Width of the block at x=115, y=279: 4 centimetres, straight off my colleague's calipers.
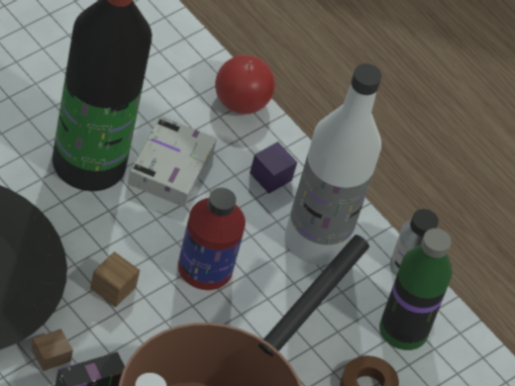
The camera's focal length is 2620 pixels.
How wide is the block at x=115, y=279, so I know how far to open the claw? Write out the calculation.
Actual size = 4.0 cm (as stated)
There's nothing to calculate: the width is 4.0 cm.
